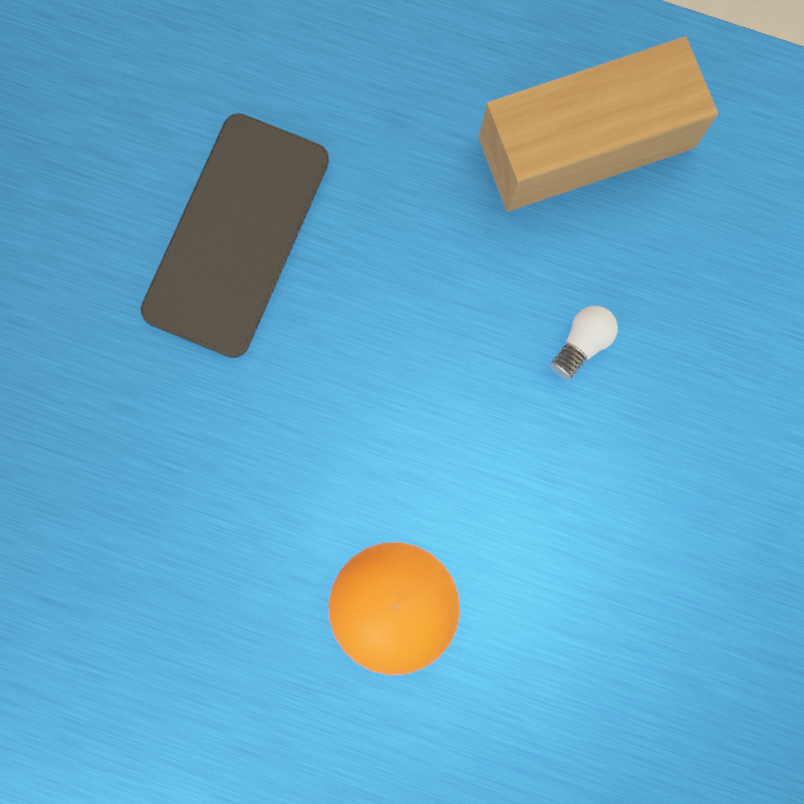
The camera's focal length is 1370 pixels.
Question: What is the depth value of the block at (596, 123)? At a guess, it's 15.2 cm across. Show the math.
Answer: Real size ≈ 6.9 cm
Edges: (580, 71), (614, 174)
Apparent size = √((614 − 580)² + (174 − 71)²) = 108 px
Distance = focal length × real size / apparent size = 1370 × 6.9 / 108 = 87.5 cm
